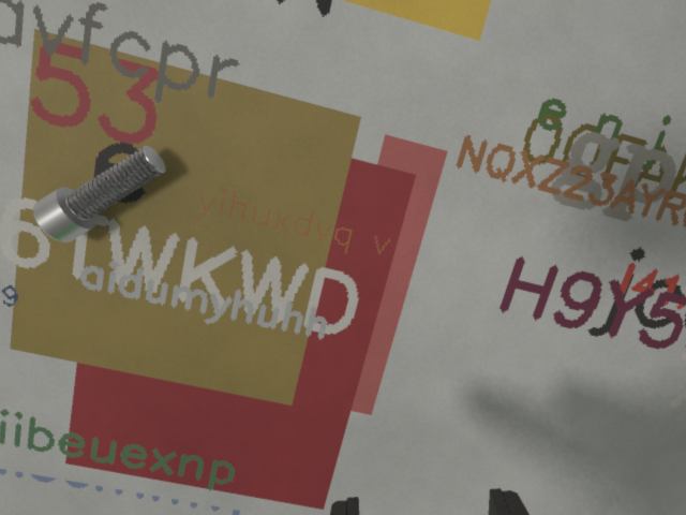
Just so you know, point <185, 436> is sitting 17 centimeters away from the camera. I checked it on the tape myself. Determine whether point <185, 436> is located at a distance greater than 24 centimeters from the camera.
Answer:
no
